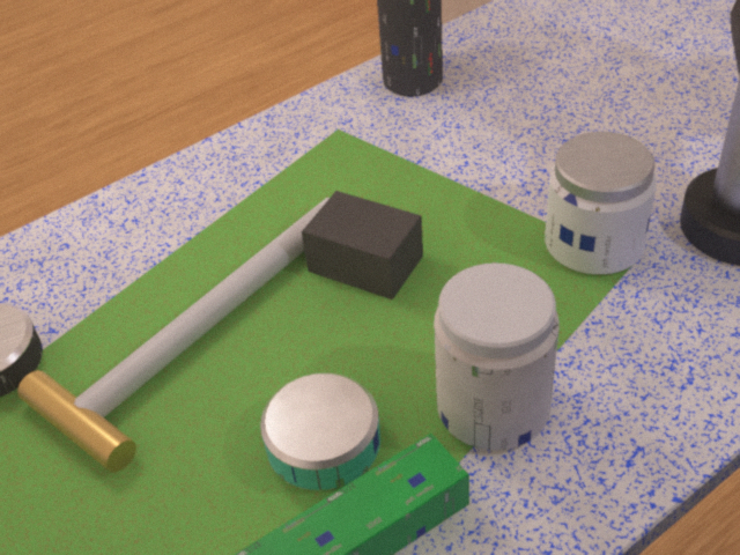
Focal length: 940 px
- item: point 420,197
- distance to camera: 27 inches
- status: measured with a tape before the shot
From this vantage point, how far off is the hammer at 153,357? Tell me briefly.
That's 22.5 inches.
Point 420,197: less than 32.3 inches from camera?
Yes
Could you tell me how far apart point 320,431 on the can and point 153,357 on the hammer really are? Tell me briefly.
It comes to 5 inches.
